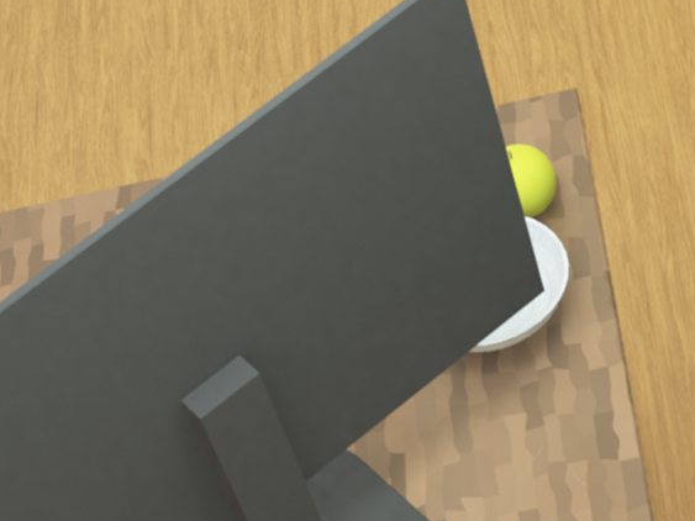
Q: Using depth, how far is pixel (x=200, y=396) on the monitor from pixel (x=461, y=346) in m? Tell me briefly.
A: Somewhere around 0.3 m.
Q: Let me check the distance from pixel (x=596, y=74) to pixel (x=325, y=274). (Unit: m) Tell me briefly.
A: It's about 1.7 m.
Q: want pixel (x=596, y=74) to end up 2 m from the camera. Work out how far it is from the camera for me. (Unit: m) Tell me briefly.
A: Roughly 3.4 m.
